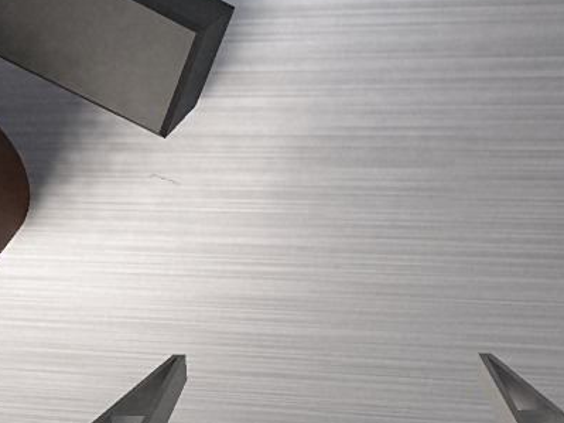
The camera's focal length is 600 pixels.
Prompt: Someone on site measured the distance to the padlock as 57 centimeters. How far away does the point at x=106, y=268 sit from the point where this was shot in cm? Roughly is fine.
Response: 19 centimeters.

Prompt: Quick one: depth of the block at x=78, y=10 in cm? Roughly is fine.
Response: 12 centimeters.

